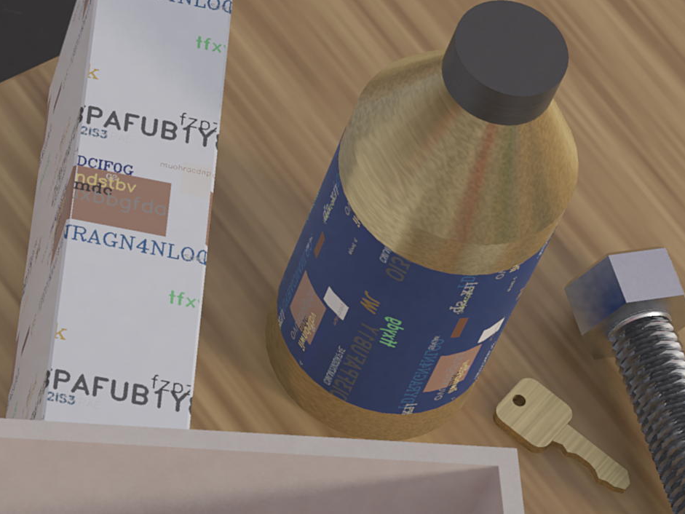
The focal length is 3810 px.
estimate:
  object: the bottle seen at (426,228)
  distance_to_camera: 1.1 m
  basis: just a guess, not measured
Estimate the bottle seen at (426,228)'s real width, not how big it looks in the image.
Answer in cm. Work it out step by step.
Distance ≈ 100.9 cm
Edge pixels: (330, 166), (533, 269)
Span in pixels = √((533 - 330)² + (269 - 166)²) = 228 px
True span = distance × span in pixels / focal length = 100.9 × 228 / 3810 = 6.0 cm
